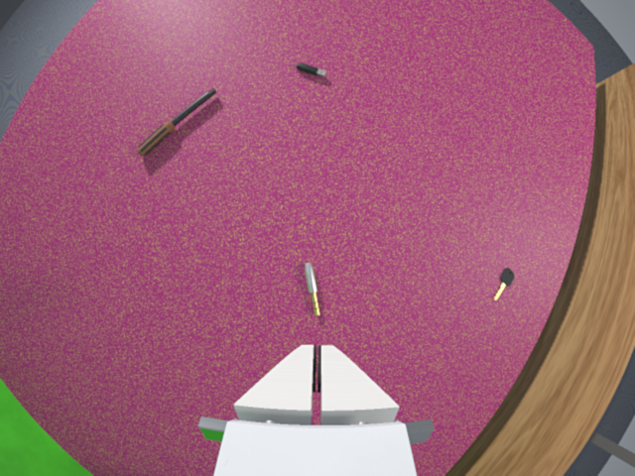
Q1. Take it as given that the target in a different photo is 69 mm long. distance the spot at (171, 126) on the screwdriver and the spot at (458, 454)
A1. Approximately 679 mm.

